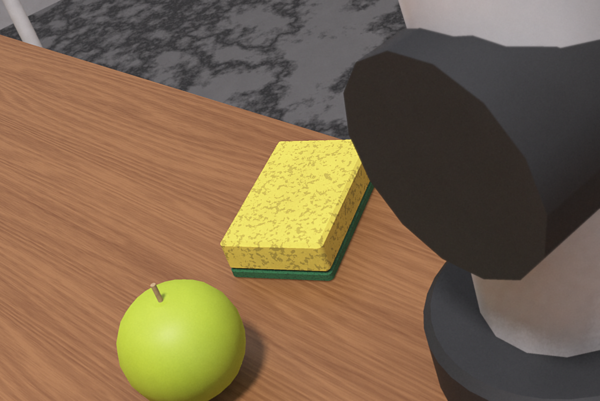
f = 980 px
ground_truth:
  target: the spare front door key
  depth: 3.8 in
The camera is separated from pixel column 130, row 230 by 23.7 in.
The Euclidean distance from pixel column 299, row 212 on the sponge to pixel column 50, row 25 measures 116.6 in.
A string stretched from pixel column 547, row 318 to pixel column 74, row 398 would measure 9.8 in.
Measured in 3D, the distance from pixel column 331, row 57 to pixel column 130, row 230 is 80 in.
